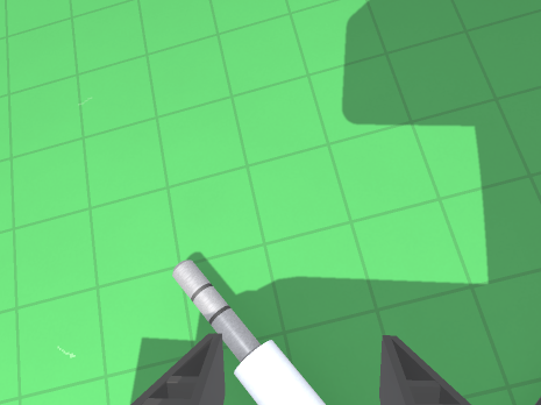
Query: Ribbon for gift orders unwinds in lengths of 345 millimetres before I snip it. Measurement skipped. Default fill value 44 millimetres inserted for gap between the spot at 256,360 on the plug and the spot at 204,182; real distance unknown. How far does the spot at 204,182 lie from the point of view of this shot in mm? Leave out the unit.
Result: 153
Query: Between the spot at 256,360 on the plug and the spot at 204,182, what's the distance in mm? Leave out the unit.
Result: 54
